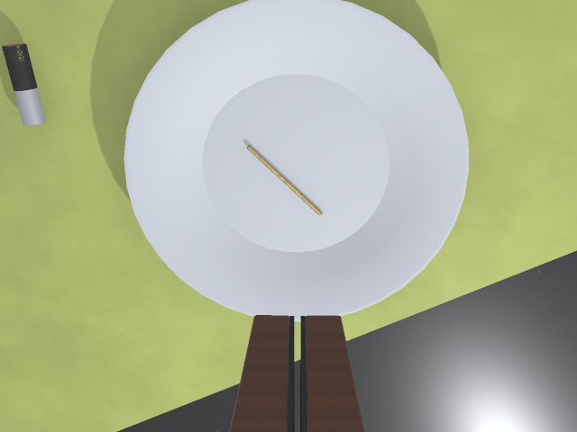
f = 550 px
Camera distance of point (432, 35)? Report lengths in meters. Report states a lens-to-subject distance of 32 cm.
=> 0.32m
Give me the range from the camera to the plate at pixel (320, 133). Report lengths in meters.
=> 0.341m
